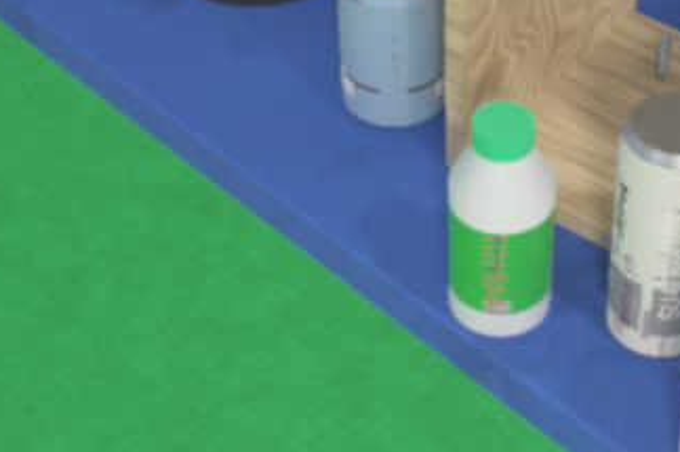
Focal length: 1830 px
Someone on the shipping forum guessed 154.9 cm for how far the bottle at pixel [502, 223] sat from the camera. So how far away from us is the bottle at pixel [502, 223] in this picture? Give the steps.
True size ~ 5.0 cm
Opposite edges: (449, 218), (552, 218)
Size in pixels = 552 - 449 = 103 px
Distance = focal length * true size / size in pixels = 1830 * 5.0 / 103 = 88.8 cm
